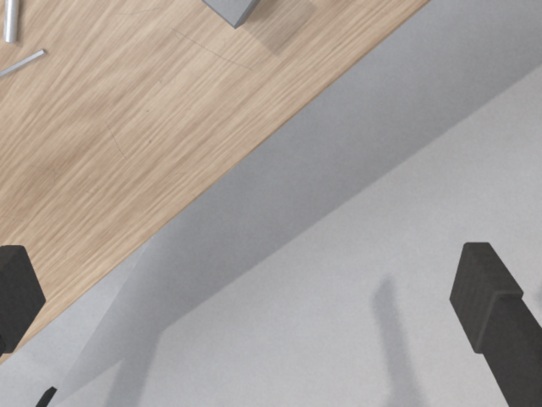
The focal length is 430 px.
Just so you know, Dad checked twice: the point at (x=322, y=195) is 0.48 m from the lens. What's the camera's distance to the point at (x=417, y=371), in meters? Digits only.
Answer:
0.218
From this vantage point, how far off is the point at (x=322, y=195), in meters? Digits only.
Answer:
0.48
